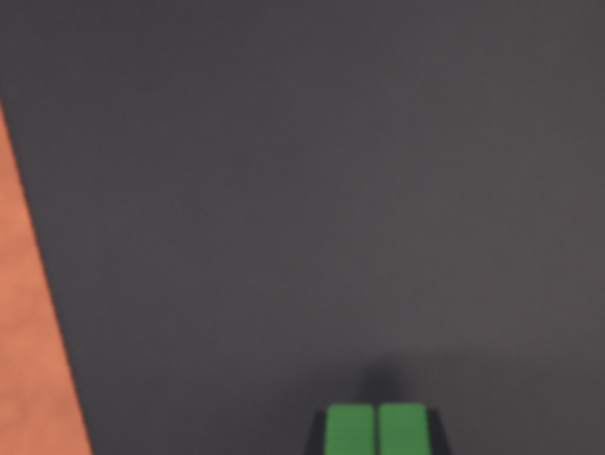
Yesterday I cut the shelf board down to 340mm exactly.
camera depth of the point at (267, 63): 122mm
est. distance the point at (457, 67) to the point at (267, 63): 34mm
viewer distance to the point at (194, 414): 122mm
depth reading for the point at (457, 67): 121mm
